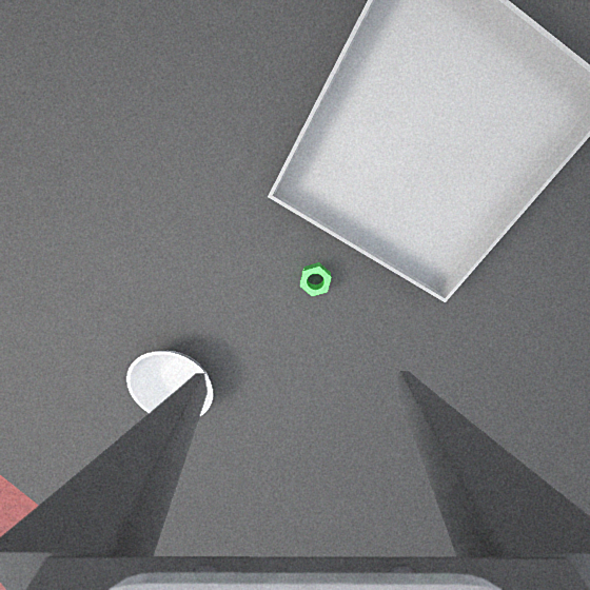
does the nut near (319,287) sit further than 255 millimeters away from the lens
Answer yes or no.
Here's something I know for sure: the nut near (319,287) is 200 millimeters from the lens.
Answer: no
